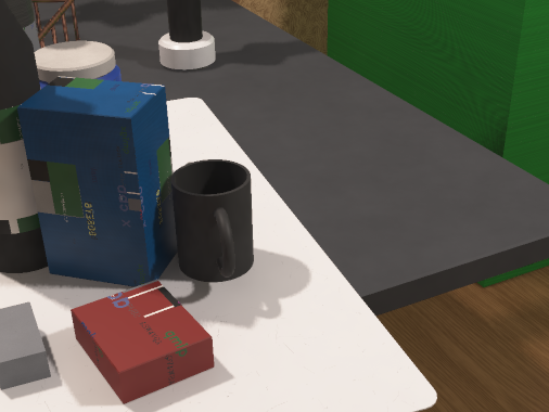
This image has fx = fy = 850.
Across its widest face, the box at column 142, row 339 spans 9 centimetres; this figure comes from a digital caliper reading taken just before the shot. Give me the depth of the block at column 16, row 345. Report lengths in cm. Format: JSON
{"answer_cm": 71}
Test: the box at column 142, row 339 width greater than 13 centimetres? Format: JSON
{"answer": false}
